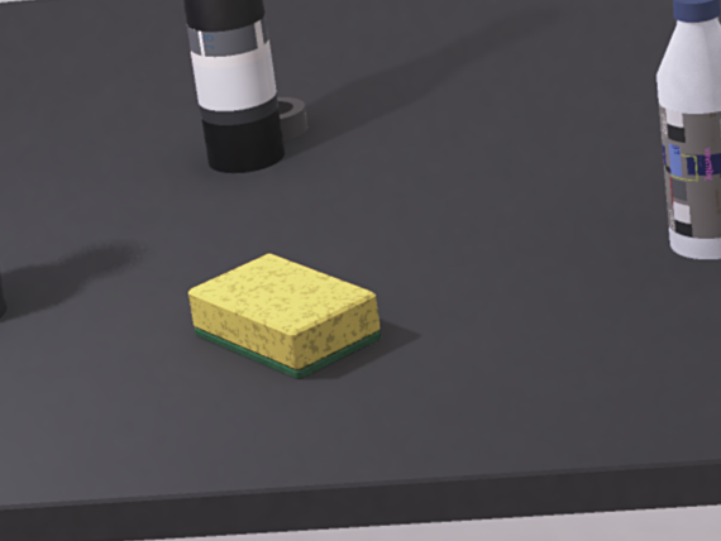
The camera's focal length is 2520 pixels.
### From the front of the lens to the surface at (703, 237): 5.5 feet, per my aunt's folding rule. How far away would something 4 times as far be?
22 feet

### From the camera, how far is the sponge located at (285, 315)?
5.3 feet

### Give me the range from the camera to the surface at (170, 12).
7.6 feet

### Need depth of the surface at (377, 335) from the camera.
5.3 feet

